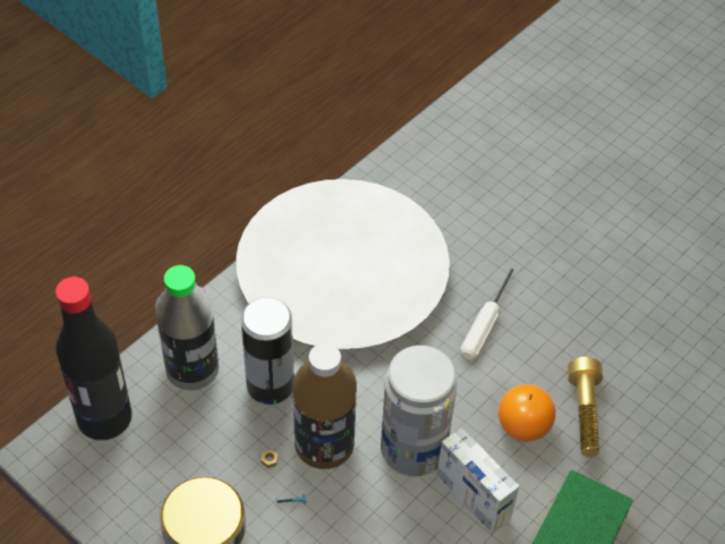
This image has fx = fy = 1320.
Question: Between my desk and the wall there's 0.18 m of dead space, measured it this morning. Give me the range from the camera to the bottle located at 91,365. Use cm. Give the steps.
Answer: True size ≈ 5.7 cm
Edge pixels: (61, 365), (118, 351)
Apparent size = √((118 − 61)² + (365 − 351)²) = 59 px
Distance from the camera = focal length × true size / apparent size = 1320 × 5.7 / 59 = 127.5 cm
